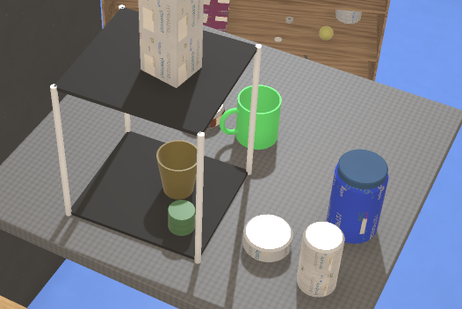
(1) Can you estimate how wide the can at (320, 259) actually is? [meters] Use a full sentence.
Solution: The width of the can at (320, 259) is 0.06 meters.
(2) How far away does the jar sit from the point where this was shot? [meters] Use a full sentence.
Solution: Relative to the camera, the jar sits at a depth of 1.56 meters.
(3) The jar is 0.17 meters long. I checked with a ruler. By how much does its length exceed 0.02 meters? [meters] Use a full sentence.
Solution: That would be 0.15 meters.
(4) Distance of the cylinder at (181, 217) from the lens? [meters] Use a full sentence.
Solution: Along the camera's viewing axis, the cylinder at (181, 217) is 1.65 meters out.
